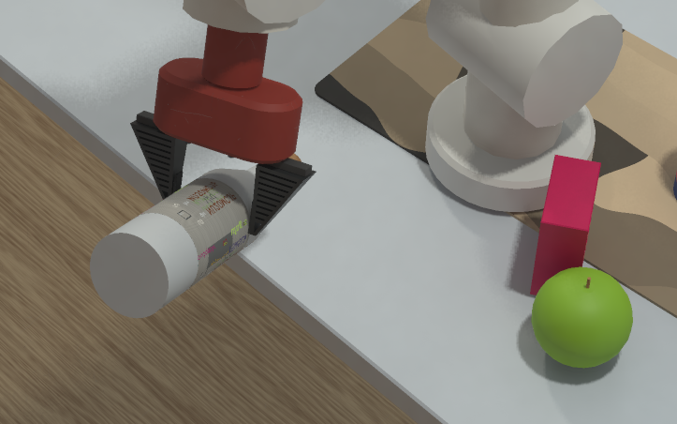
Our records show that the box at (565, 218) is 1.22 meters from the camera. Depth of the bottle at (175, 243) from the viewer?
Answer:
1.1 meters
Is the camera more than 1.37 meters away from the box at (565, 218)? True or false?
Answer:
False
